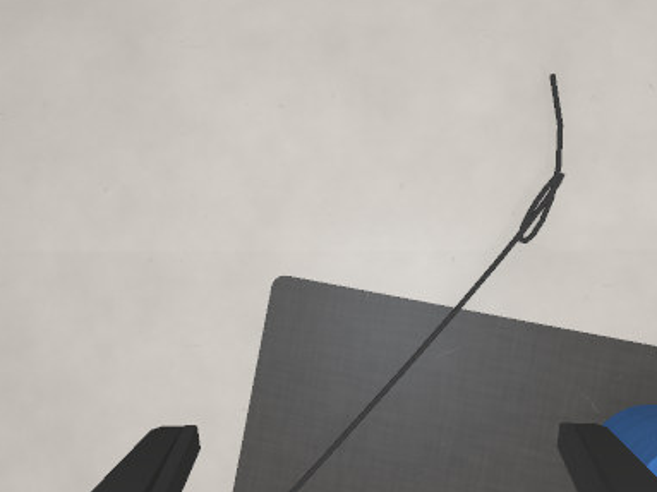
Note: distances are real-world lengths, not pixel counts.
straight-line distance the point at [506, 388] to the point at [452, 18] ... 250 millimeters.
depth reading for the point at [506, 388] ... 359 millimeters.
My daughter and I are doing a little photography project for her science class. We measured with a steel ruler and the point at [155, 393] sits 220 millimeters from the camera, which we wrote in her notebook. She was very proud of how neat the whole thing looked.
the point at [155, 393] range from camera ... 220 millimeters.
